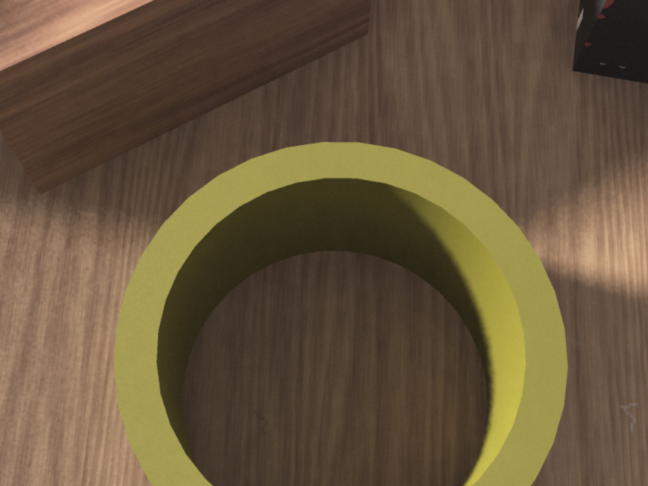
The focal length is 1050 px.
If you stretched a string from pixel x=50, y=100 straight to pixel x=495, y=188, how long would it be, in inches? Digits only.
4.6

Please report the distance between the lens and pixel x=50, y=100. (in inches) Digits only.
9.5

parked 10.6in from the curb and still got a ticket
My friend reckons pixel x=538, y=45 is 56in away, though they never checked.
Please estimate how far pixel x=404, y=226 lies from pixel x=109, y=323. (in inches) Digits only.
3.1

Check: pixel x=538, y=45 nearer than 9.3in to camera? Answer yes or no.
no

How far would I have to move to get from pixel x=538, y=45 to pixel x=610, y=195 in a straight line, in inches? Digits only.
1.9

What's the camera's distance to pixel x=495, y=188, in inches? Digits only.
11

